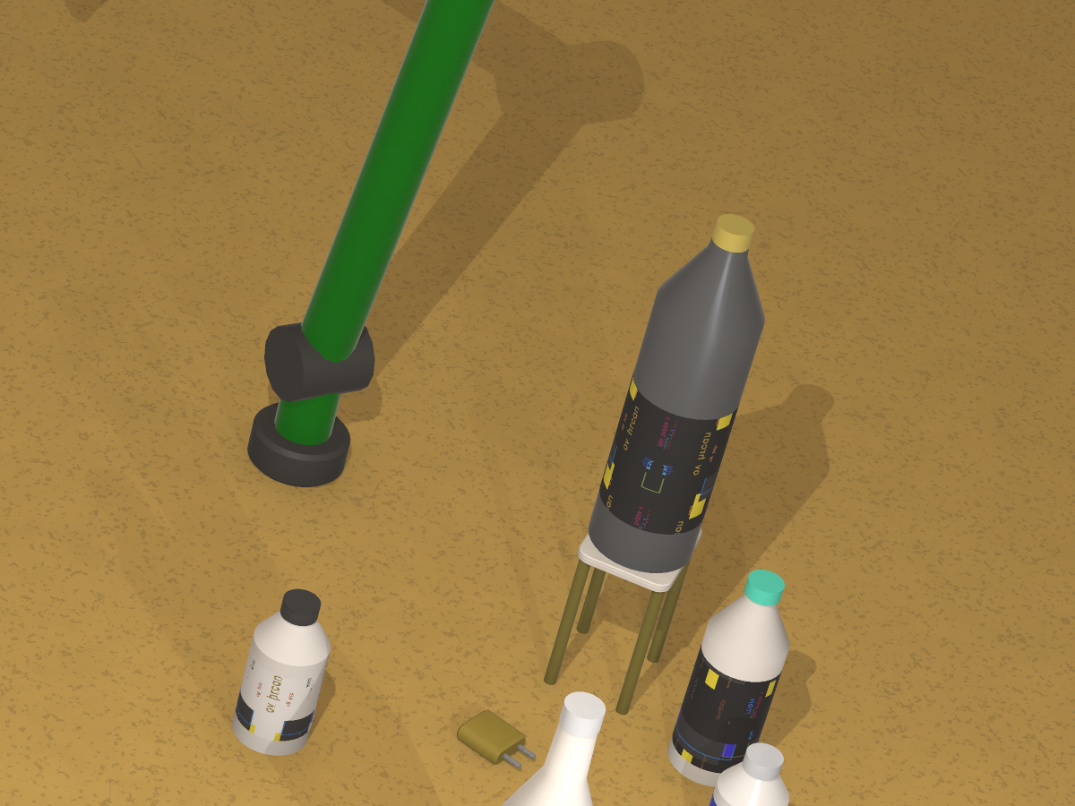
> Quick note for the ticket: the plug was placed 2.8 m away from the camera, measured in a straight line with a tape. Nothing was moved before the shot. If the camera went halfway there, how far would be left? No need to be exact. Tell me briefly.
Going by the figure you gave, it's 1.4 m.
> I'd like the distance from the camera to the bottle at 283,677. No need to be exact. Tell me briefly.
2.7 m.
